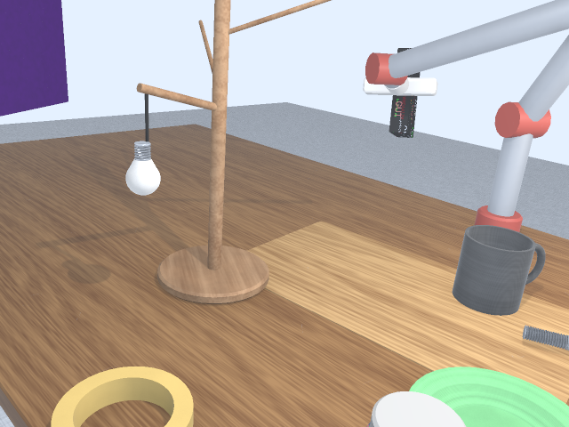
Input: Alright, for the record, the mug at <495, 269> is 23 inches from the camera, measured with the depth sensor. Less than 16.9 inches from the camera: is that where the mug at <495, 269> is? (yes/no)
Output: no
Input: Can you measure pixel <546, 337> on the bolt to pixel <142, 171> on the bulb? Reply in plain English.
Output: The straight-line distance between pixel <546, 337> on the bolt and pixel <142, 171> on the bulb is 17.5 inches.
